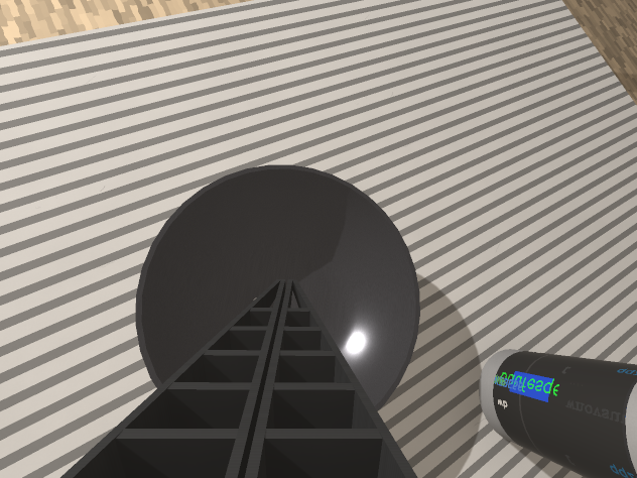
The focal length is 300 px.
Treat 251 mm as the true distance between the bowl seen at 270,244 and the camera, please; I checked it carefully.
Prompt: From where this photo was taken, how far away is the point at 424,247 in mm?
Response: 286

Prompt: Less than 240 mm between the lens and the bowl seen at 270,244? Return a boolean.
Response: False

